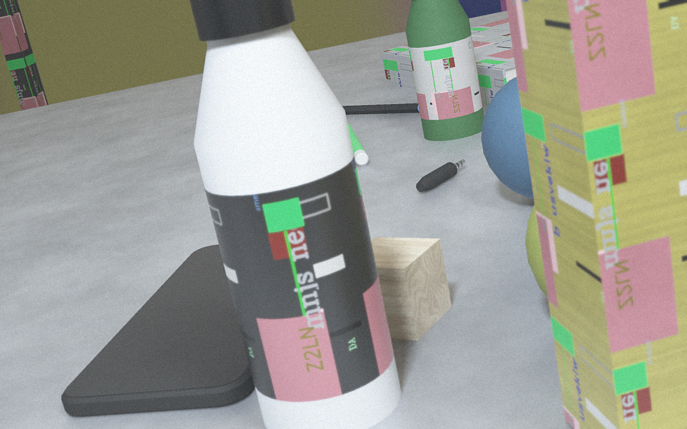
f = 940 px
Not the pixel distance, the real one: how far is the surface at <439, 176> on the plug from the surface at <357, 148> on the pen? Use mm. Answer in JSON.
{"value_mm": 103}
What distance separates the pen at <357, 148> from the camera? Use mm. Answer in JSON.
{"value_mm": 627}
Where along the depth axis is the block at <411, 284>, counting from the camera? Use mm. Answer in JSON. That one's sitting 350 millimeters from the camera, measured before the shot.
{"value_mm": 350}
